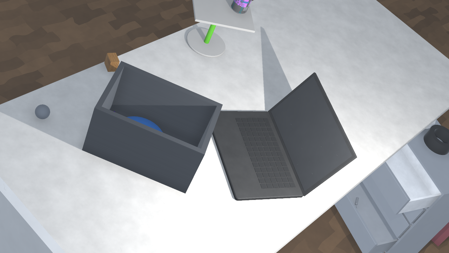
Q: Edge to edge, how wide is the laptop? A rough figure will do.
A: Approximately 0.4 m
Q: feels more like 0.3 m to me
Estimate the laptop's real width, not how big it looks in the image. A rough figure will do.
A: Approximately 0.4 m
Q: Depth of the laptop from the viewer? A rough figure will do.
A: Approximately 2.1 m
